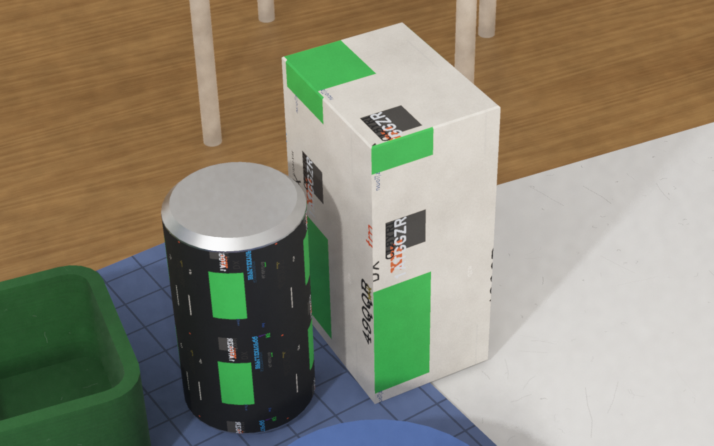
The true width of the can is 6 cm.
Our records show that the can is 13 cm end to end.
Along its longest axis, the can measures 13 cm.
